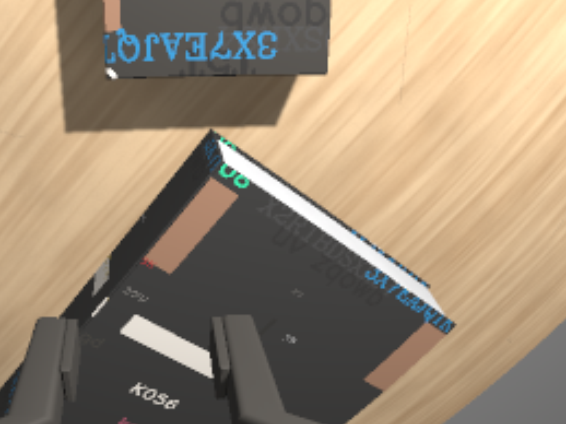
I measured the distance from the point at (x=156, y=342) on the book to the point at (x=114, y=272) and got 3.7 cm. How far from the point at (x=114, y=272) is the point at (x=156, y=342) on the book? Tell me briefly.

3.7 cm

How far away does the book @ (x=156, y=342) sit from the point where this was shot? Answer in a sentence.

That's 25 cm.

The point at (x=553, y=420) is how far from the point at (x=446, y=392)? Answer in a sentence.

It comes to 209.1 cm.

